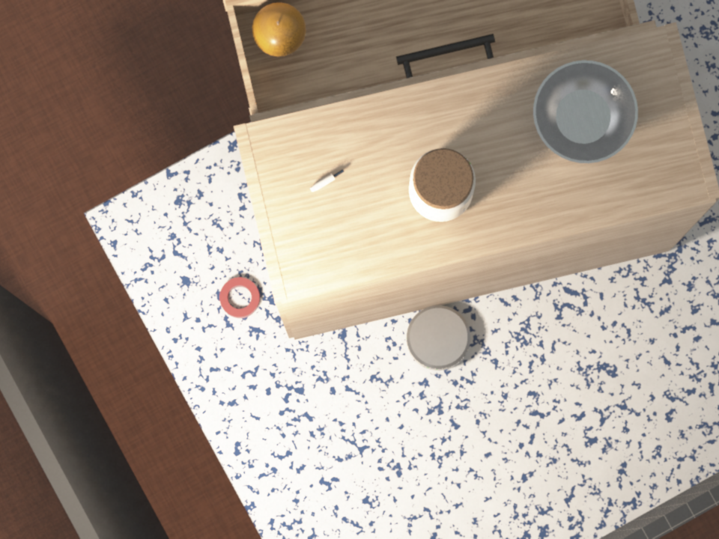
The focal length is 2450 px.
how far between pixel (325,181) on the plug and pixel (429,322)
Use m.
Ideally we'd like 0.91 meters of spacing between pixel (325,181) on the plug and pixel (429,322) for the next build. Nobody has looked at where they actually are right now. About 0.47 meters.
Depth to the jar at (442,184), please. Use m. About 2.75 meters.
